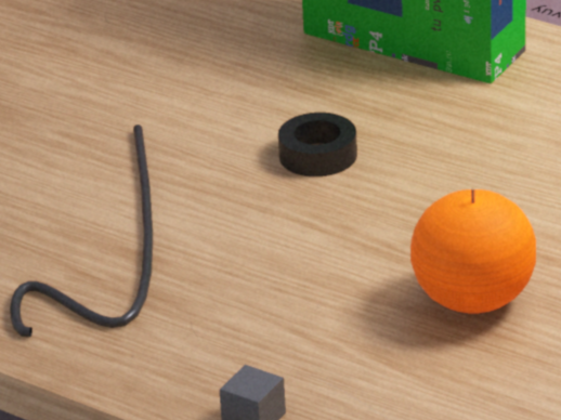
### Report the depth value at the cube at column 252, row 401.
1.4m

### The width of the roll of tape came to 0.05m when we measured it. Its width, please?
0.05m

